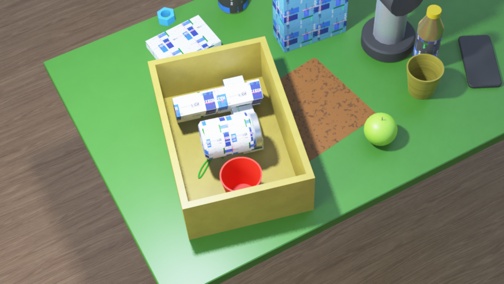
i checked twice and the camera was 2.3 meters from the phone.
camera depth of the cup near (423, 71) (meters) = 2.3
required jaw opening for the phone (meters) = 0.1
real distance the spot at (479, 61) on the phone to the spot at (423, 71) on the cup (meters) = 0.2
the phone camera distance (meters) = 2.3
